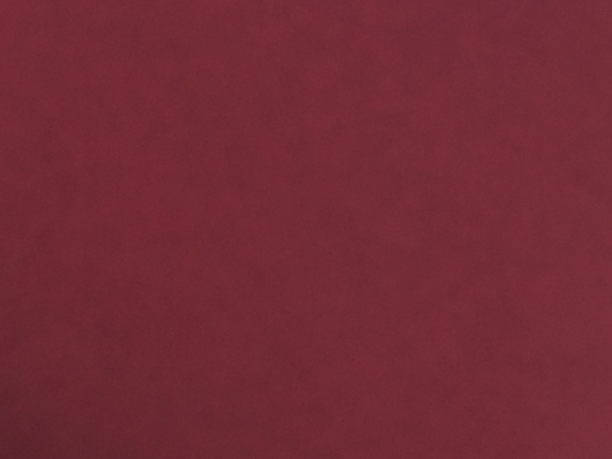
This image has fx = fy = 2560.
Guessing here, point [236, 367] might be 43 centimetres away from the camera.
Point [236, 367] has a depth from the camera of 39.5 centimetres.
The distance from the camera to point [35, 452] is 46.9 centimetres.
